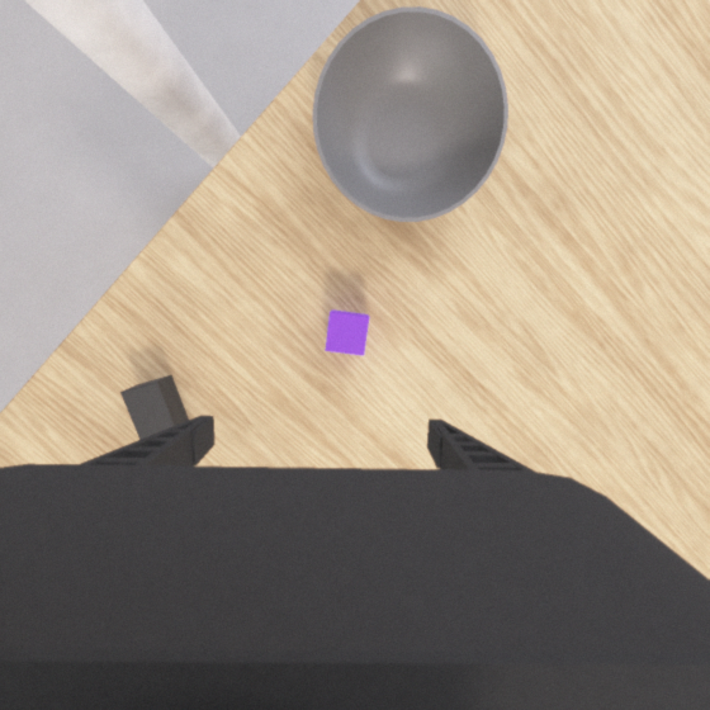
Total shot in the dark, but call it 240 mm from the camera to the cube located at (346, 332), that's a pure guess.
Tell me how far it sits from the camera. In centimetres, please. 29.4 cm
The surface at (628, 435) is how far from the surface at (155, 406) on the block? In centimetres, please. 43.3 cm
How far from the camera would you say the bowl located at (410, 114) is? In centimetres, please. 29.1 cm
